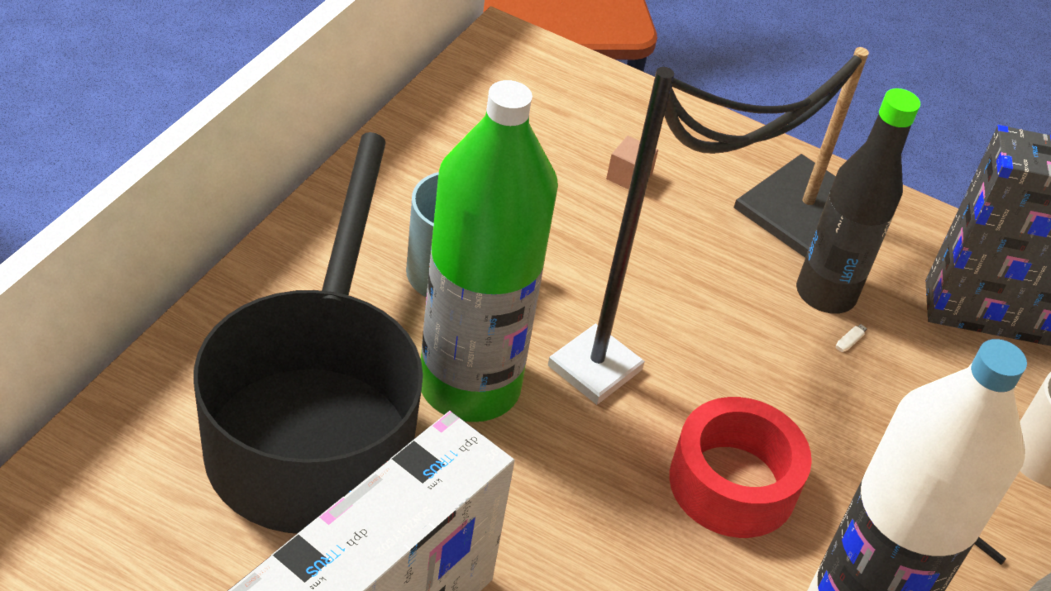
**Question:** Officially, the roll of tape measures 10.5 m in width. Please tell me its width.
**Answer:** I think there's been a mix-up: it looks like 10.5 centimetres, not 10.5 m.

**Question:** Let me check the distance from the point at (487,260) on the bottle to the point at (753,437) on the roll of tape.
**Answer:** about 29.5 centimetres

